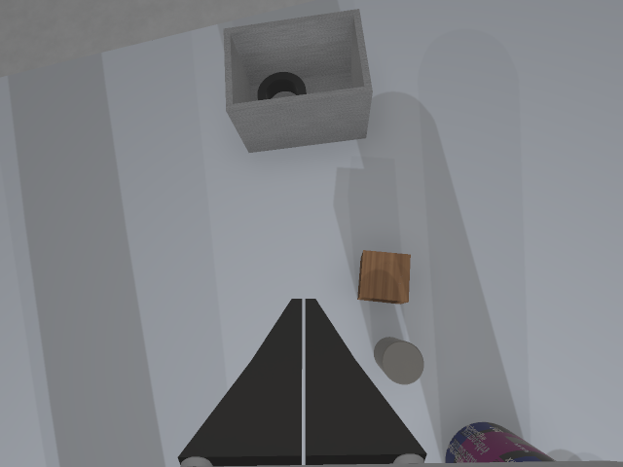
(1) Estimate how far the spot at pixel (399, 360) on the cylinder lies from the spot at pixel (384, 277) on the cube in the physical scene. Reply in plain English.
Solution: A string stretched from the spot at pixel (384, 277) on the cube to the spot at pixel (399, 360) on the cylinder would measure 6.4 cm.
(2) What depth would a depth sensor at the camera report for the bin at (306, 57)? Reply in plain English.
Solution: The distance from the camera to the bin at (306, 57) is 33.5 cm.
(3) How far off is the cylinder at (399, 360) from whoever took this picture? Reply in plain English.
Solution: The camera depth at the cylinder at (399, 360) is 23.2 cm.
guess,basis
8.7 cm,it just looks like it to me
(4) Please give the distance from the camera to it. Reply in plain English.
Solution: Along the camera's viewing axis, the cylinder at (399, 360) is 23.2 cm out.
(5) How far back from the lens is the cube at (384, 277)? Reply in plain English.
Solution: In camera coordinates, the cube at (384, 277) has a depth of 26.9 cm.
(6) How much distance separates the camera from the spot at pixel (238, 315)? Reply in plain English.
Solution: The depth of the spot at pixel (238, 315) is 30.9 cm.
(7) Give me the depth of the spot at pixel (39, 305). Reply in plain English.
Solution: Seen from the camera, the spot at pixel (39, 305) lies at a depth of 32.7 cm.
